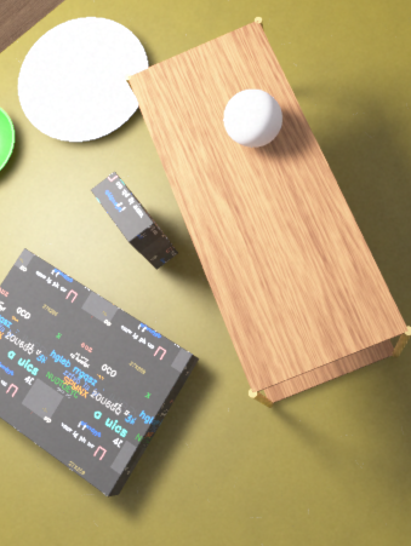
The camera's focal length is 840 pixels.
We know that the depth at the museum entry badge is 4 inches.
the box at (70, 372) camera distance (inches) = 45.3
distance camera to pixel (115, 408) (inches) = 44.6
